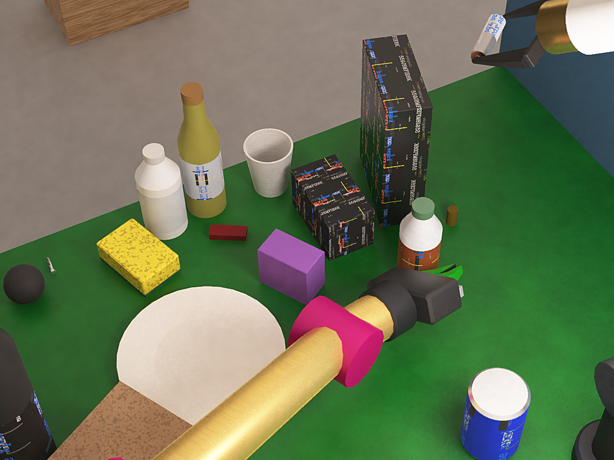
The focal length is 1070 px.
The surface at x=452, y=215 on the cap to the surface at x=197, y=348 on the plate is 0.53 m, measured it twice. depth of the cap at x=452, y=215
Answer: ~1.97 m
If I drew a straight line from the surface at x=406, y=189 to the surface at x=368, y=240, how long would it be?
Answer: ~0.12 m
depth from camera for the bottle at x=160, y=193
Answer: ~1.89 m
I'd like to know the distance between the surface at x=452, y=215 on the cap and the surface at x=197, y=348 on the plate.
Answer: 0.53 m
